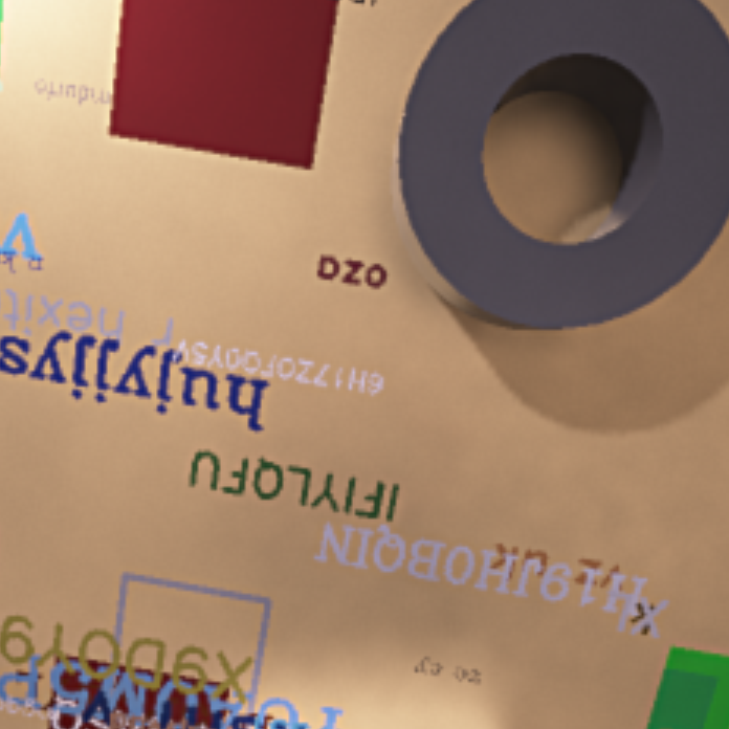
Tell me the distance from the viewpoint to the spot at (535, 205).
161 mm
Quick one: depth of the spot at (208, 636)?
159 mm
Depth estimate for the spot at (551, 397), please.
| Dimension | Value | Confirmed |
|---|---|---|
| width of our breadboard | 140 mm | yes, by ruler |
161 mm
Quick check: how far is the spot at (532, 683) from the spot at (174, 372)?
111 mm
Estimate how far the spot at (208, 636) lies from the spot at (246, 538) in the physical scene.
26 mm
